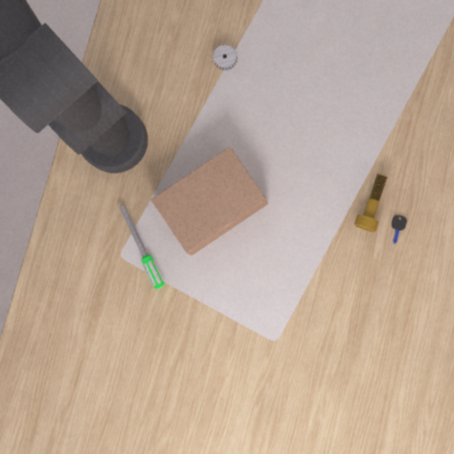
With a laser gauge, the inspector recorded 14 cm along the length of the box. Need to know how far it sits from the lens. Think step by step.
Physical size = 14.0 cm (given)
Endpoints: (169, 228), (249, 175)
Apparent size = √((249 − 169)² + (228 − 175)²) = 96 px
Focal length ≈ 870 px
Distance = focal length × physical size ÷ apparent size = 870 × 14.0 ÷ 96 = 126.9 cm
